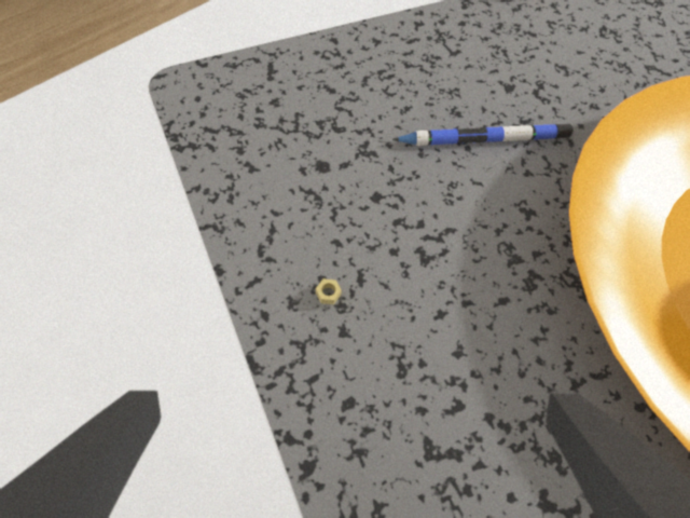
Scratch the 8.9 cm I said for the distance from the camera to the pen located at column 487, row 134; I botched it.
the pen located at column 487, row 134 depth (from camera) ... 26 cm.
